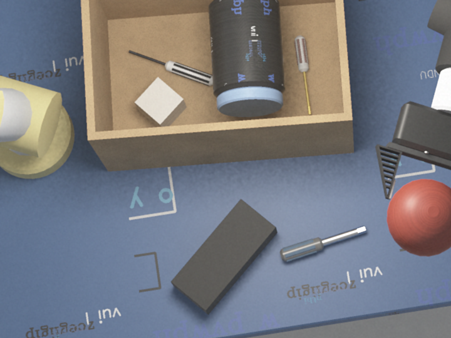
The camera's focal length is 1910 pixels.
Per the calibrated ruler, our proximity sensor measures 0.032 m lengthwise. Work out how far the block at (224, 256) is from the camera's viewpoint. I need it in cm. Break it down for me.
Actual span ≈ 13.0 cm
Opposite edges: (189, 298), (259, 214)
Apparent span = √((259 − 189)² + (298 − 214)²) = 109 px
Distance = focal length × actual span / apparent span = 1910 × 13.0 / 109 = 227.8 cm
